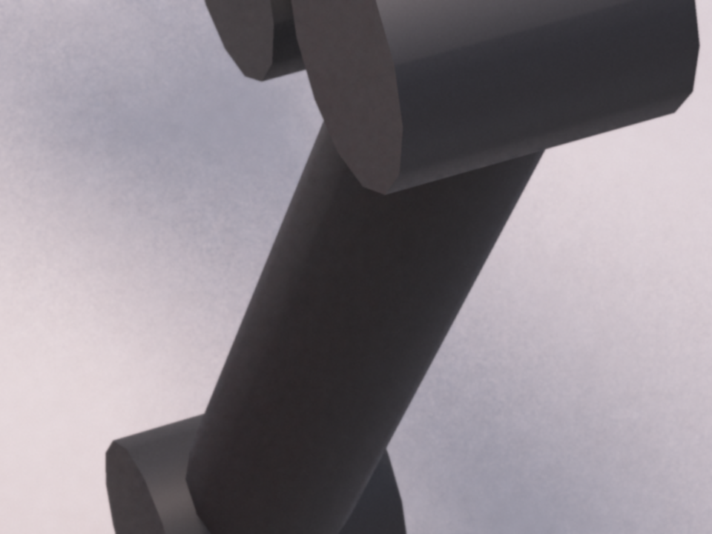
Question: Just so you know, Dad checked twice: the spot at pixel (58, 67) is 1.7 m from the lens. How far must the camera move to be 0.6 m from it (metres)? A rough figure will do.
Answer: That comes to 1.1 m.

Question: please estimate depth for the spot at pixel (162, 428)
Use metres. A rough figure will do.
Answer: Depth: 1.46 m.

